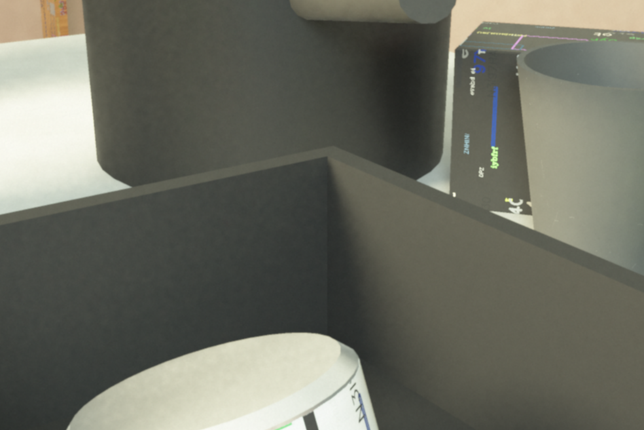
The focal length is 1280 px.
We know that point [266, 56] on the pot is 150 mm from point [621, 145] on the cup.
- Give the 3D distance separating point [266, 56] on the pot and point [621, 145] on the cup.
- 150 mm.
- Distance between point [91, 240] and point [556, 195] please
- 171 mm.
